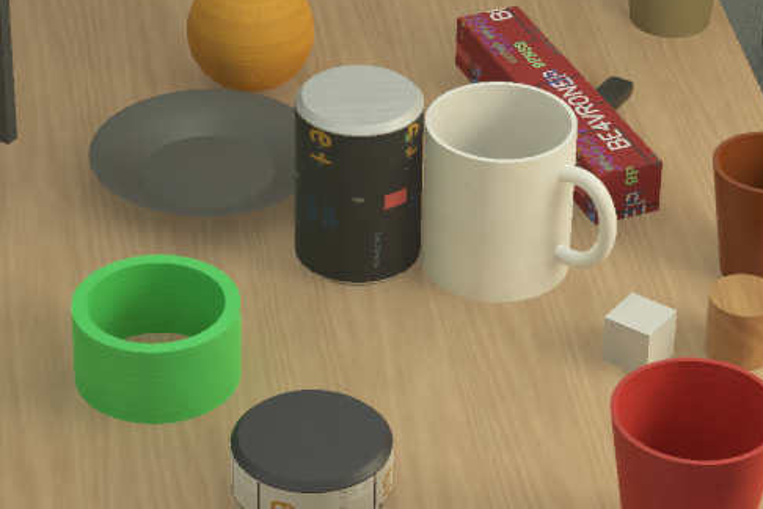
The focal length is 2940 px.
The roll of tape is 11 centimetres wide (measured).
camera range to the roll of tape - 201 centimetres
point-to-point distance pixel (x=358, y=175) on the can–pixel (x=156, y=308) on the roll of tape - 17 centimetres
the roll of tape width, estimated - 11 centimetres
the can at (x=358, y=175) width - 9 centimetres
